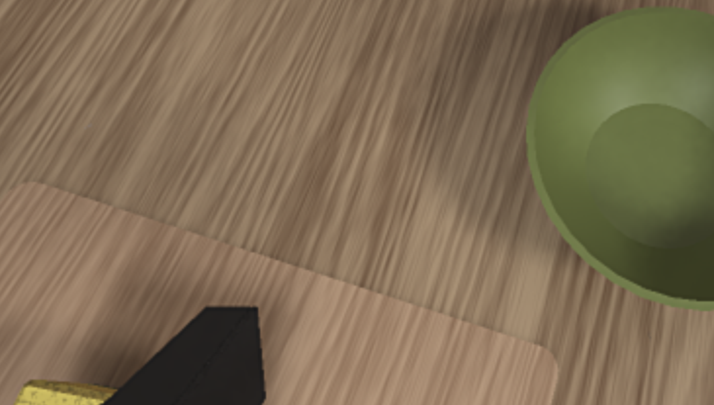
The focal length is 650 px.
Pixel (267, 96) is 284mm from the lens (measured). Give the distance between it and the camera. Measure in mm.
284
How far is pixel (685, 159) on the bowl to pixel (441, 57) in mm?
115
